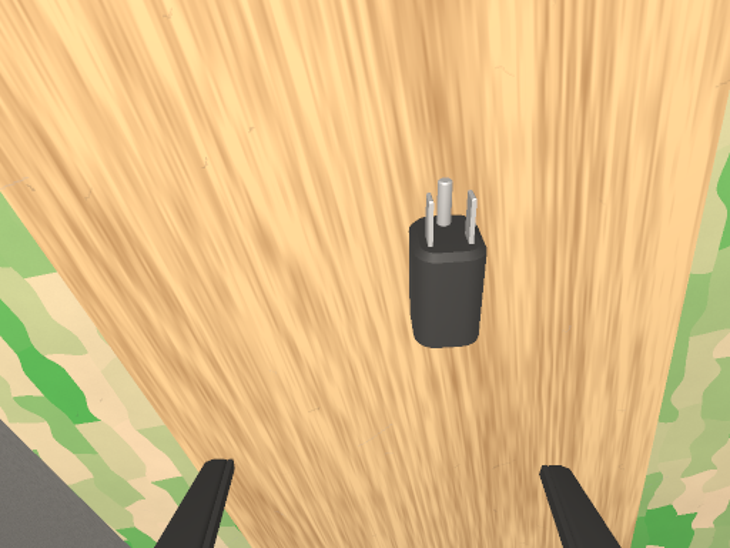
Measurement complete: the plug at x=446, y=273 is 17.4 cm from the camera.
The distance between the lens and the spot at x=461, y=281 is 17.6 cm.
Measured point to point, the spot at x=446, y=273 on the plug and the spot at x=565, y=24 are 8.9 cm apart.
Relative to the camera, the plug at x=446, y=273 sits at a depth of 17.4 cm.
